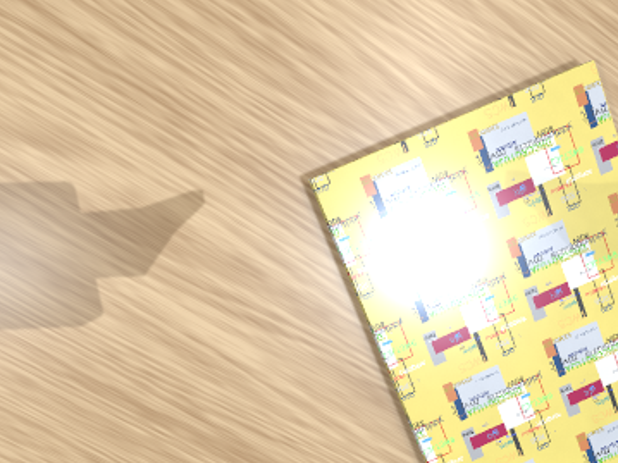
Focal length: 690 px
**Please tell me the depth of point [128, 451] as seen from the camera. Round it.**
40cm

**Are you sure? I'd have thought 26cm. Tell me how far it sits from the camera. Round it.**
40cm

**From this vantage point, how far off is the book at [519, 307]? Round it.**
39cm

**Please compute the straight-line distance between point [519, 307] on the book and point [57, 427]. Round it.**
27cm

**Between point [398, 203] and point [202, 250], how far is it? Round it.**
11cm

